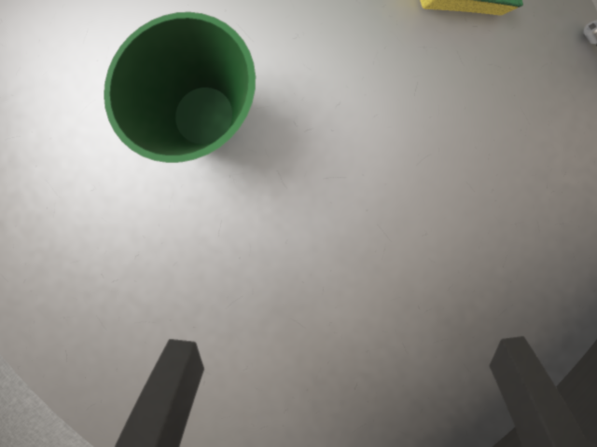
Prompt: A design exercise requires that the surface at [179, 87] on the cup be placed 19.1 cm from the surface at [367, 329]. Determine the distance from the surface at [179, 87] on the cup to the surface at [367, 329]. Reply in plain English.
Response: Measured point to point, the surface at [179, 87] on the cup and the surface at [367, 329] are 23.5 cm apart.

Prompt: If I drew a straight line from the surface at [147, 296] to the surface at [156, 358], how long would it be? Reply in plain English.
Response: The distance from the surface at [147, 296] to the surface at [156, 358] is 5.6 cm.

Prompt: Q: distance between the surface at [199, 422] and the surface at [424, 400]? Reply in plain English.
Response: Taking depth into account, the surface at [199, 422] and the surface at [424, 400] are 22.4 cm apart.

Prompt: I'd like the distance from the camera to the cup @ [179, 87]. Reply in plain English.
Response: The camera is separated from the cup @ [179, 87] by 19.9 cm.

